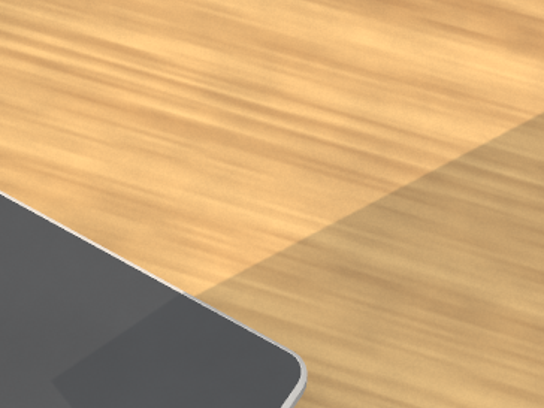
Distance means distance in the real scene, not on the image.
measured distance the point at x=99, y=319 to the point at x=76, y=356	0.6 inches
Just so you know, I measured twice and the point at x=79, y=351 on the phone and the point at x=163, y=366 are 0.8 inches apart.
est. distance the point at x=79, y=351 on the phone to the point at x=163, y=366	0.8 inches
